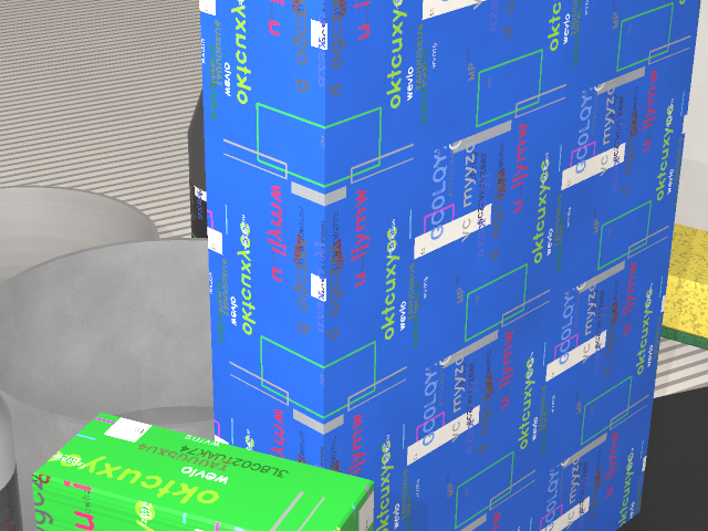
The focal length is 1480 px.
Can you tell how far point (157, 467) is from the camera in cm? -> 42.6 cm
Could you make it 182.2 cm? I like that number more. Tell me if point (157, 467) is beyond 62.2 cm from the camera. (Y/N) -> N
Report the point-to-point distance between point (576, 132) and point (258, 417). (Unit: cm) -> 15.3 cm
